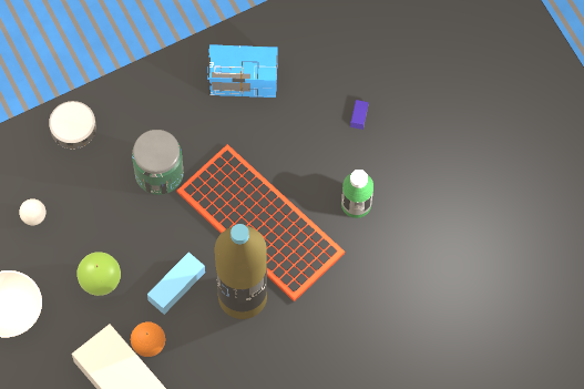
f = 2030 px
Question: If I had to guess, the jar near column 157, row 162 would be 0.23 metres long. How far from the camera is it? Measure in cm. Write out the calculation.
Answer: Actual size ≈ 12.5 cm
Opposite edges: (153, 129), (162, 194)
Apparent size = √((162 − 153)² + (194 − 129)²) = 66 px
Distance = focal length × actual size / apparent size = 2030 × 12.5 / 66 = 384.5 cm
